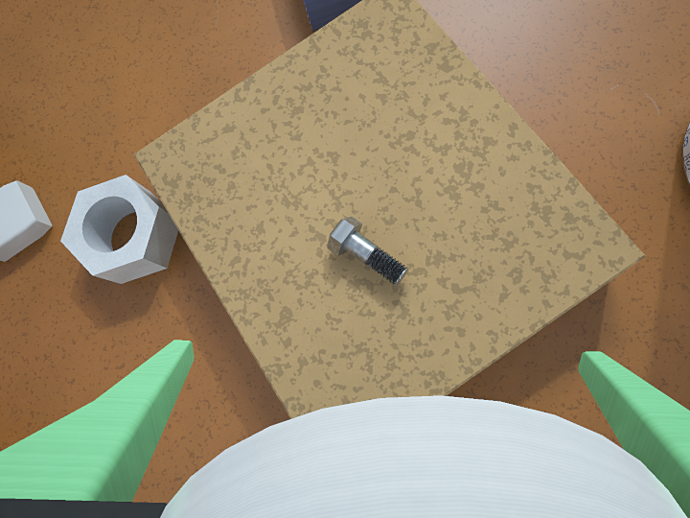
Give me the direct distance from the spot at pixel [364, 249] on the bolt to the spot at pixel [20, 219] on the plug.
approximately 16.2 centimeters

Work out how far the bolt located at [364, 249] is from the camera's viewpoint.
approximately 16.2 centimeters

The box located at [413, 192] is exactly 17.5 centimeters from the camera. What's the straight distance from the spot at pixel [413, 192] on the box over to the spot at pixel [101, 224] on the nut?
approximately 13.9 centimeters

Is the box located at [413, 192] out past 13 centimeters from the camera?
yep

